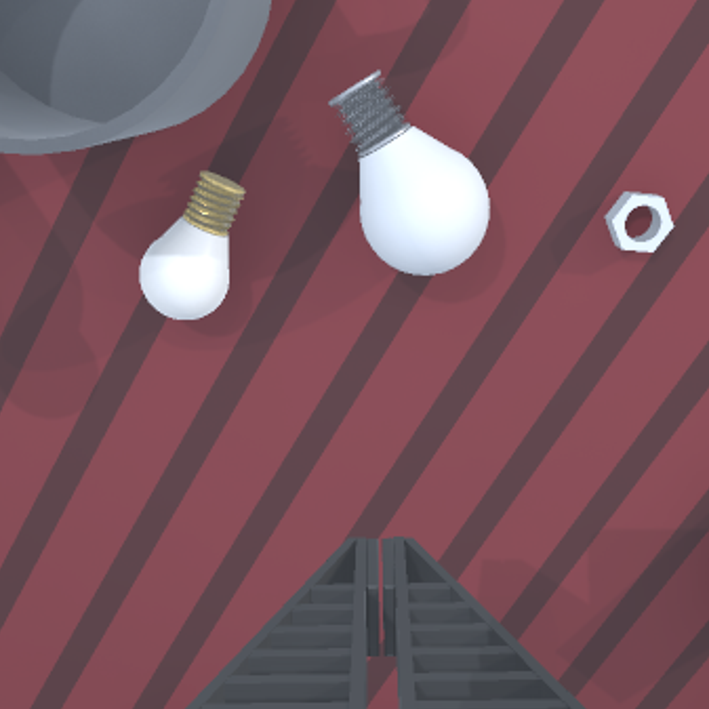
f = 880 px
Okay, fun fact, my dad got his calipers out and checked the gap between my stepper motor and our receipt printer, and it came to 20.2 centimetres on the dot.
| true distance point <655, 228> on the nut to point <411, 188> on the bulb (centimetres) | 8.2 |
